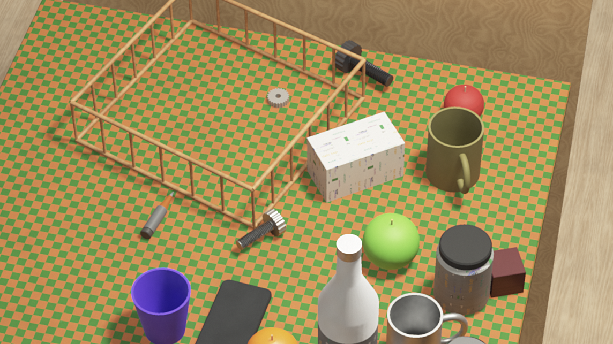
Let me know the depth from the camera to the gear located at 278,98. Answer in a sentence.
The depth is 2.82m.
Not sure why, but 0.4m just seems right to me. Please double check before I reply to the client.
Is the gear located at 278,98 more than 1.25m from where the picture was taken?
Yes
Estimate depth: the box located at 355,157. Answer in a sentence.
It's roughly 2.66m from the lens.
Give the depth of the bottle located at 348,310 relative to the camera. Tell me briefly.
2.31m or so.
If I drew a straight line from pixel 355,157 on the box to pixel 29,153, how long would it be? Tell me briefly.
Straight line: 0.49m.
